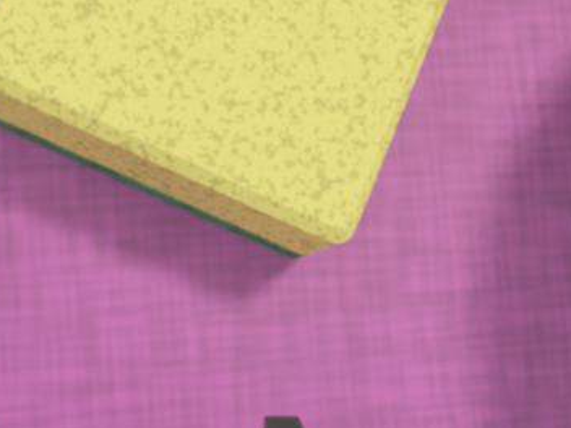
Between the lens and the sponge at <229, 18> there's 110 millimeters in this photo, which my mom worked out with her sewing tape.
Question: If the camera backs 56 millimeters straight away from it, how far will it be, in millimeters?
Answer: 166

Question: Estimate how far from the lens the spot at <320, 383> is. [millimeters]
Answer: 131

